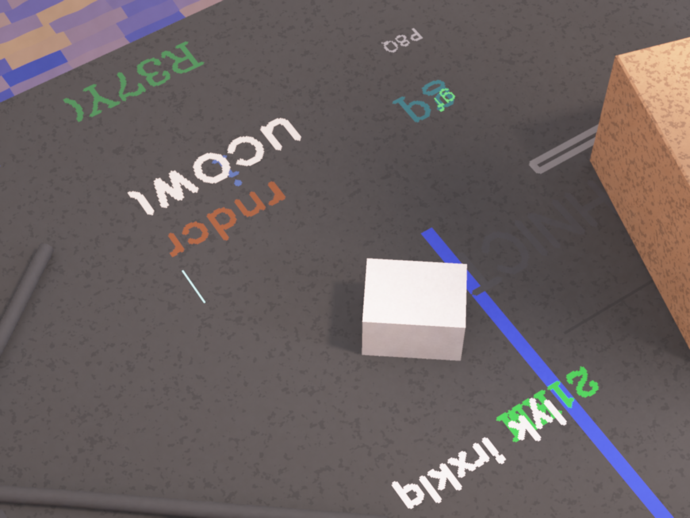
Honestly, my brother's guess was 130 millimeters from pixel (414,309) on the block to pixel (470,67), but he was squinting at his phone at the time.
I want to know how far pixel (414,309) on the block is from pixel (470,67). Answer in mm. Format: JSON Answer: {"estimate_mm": 149}
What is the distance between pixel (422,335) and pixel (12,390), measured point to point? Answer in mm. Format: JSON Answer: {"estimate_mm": 159}
